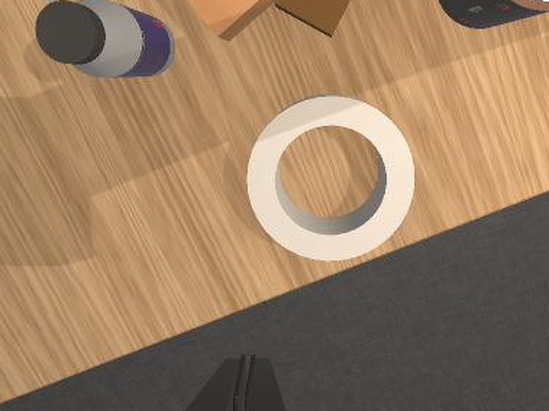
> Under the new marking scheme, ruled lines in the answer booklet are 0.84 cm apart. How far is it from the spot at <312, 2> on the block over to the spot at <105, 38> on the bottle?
14.8 cm
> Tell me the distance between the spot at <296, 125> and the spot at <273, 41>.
7.6 cm
